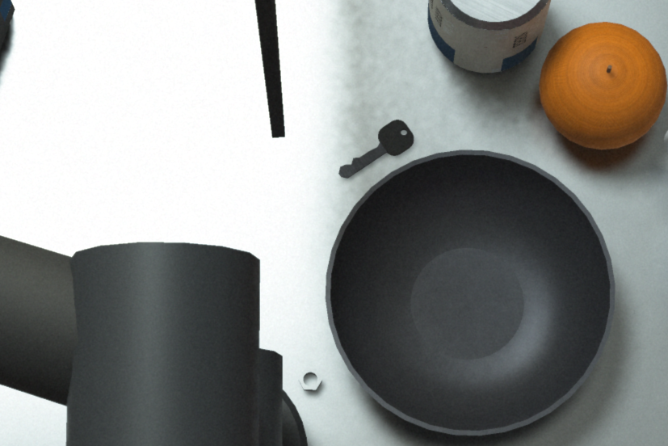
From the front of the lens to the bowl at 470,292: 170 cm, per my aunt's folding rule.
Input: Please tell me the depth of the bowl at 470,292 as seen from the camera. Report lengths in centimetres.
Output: 170 cm
